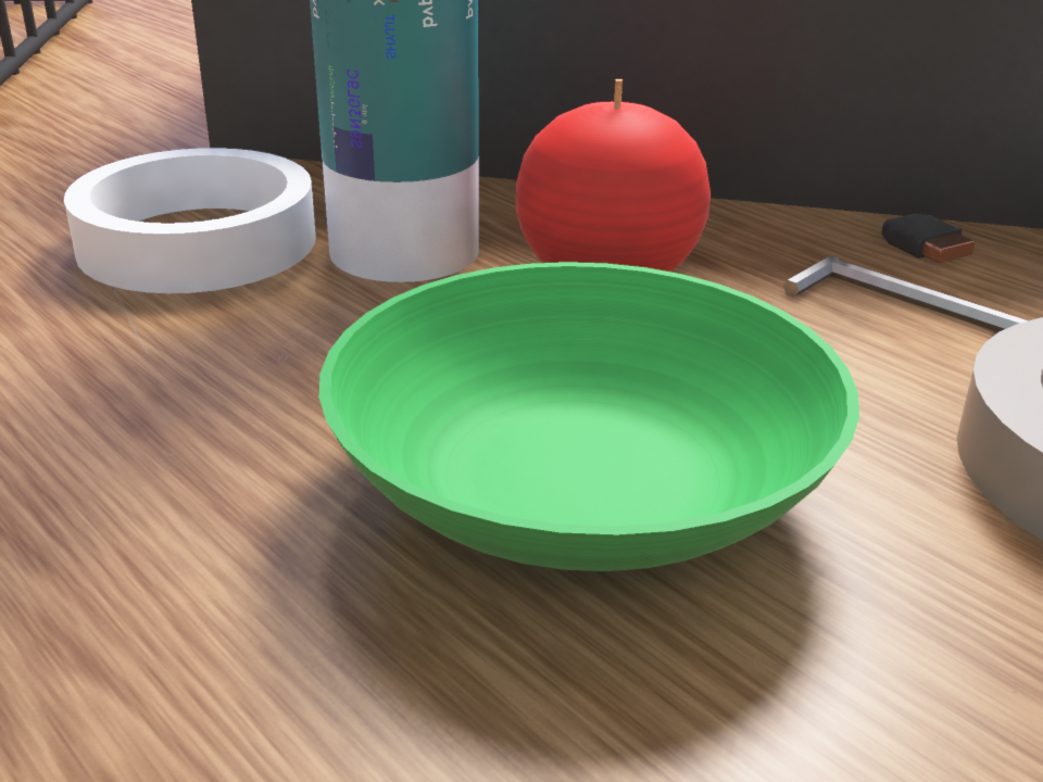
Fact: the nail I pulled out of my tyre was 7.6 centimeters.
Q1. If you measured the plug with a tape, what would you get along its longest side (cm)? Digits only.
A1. 3.5

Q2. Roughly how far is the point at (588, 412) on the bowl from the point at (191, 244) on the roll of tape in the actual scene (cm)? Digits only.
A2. 16.7

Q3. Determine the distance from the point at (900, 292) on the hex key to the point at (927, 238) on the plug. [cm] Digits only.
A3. 4.5

